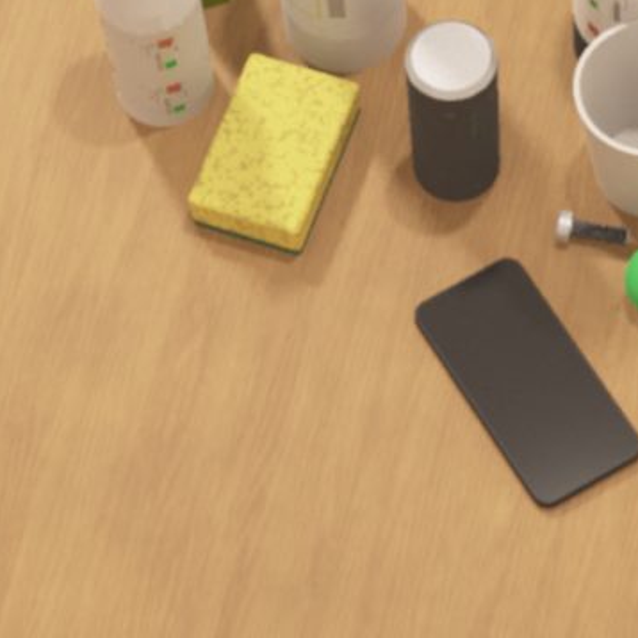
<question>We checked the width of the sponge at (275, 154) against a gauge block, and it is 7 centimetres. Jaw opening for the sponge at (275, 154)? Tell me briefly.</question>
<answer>7 centimetres, as you mentioned.</answer>
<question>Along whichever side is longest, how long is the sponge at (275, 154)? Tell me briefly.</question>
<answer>It's 11 centimetres long.</answer>
